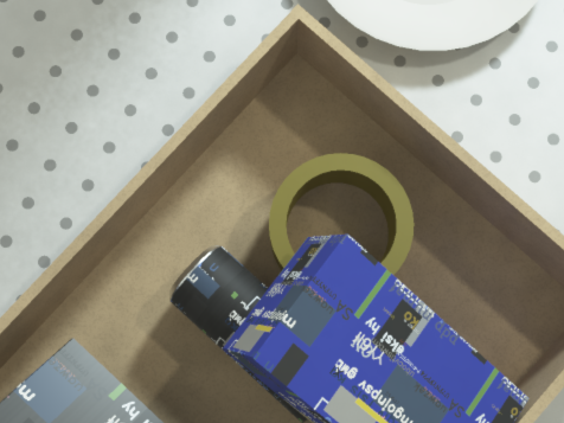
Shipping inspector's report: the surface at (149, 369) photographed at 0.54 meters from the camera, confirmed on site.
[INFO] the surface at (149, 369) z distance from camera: 0.54 meters
